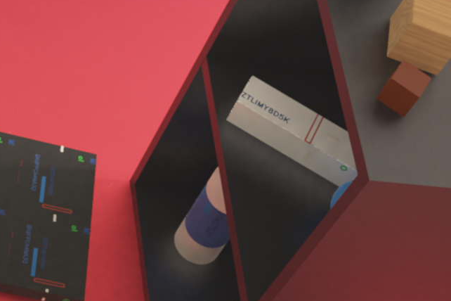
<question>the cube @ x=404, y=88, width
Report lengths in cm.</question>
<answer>3cm</answer>
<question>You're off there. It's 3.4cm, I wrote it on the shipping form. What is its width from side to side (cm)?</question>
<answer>3.4cm</answer>
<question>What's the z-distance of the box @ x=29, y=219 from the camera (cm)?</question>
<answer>183.6cm</answer>
